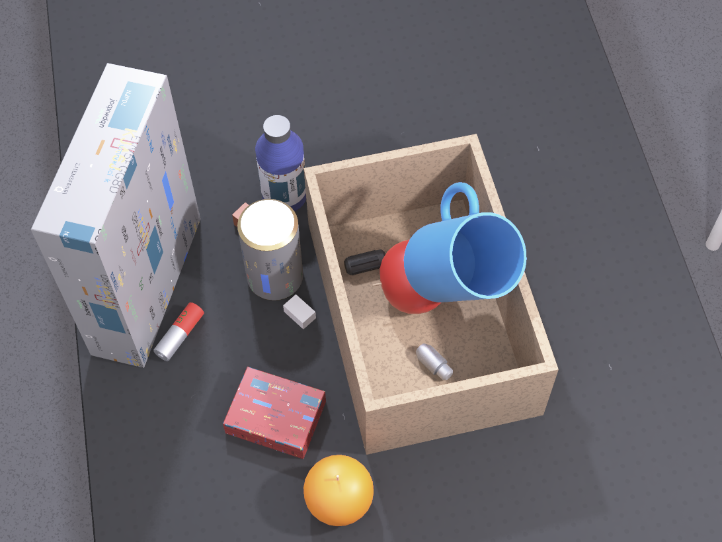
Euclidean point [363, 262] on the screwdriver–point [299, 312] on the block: 0.09m
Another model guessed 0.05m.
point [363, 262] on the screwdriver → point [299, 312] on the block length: 0.09m
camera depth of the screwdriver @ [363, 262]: 1.37m
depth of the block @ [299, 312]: 1.35m
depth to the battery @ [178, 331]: 1.34m
